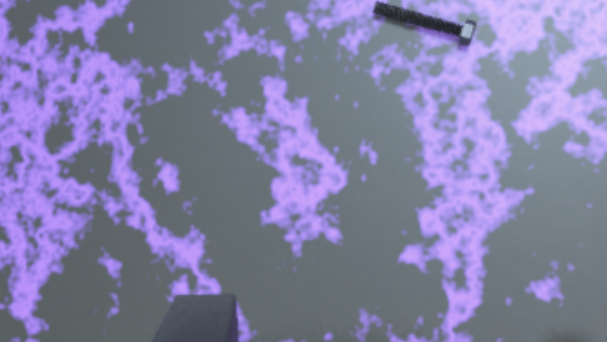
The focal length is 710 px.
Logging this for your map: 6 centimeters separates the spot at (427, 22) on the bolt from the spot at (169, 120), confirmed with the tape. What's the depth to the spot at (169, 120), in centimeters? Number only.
16
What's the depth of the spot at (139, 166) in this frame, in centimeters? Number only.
16
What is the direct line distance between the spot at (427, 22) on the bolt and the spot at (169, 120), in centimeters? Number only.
6
